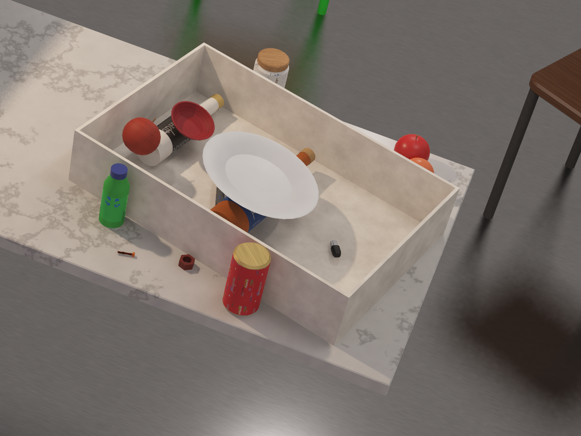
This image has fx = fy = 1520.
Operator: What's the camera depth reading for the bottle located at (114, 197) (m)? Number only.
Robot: 2.7
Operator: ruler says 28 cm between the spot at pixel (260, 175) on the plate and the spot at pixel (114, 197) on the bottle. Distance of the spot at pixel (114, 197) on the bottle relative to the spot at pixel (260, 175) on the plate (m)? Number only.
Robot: 0.28
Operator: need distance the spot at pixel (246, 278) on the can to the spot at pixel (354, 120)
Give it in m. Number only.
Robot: 1.75
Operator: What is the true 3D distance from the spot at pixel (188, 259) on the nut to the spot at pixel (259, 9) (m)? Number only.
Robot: 2.01
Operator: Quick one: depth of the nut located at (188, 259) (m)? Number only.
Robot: 2.74
